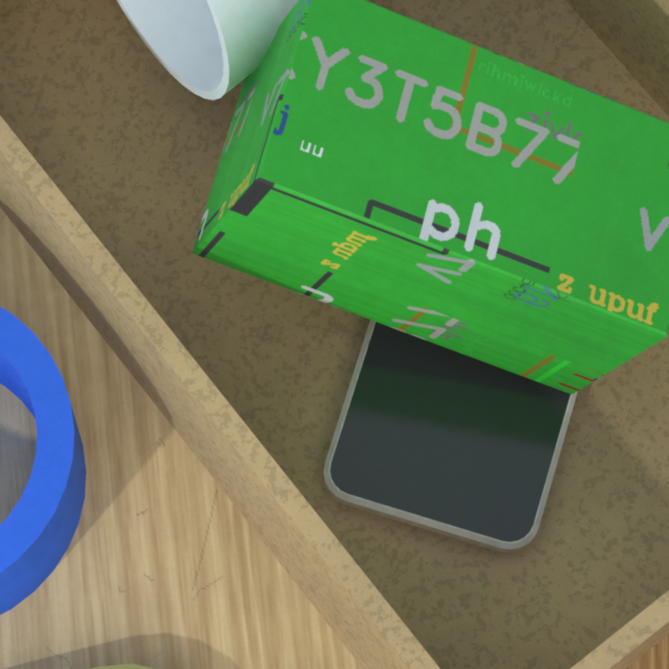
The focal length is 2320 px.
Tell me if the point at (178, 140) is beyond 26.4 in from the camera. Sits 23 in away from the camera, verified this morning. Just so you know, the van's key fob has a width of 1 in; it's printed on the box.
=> No
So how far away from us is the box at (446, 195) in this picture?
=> About 19.8 in
